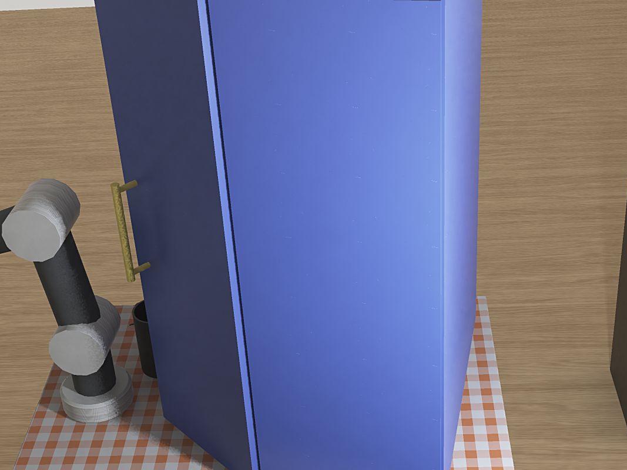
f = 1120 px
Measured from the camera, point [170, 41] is 121.7 centimeters away.
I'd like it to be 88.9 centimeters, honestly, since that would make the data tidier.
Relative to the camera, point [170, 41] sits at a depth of 121.7 centimeters.
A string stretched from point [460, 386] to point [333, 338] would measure 33.9 centimeters.
